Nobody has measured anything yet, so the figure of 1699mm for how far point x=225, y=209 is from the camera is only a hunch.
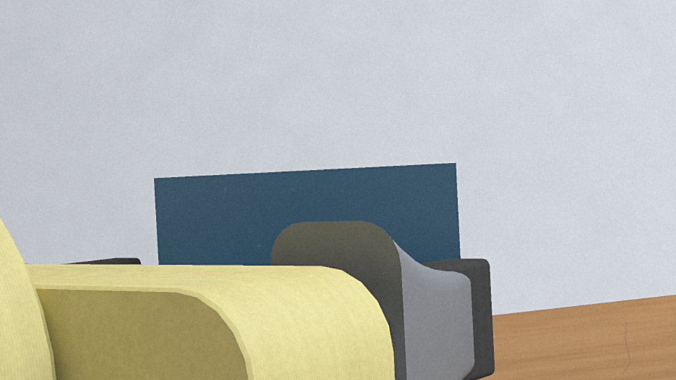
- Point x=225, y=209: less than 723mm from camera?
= yes
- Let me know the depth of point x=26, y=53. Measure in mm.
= 1229
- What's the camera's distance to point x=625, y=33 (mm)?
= 1234
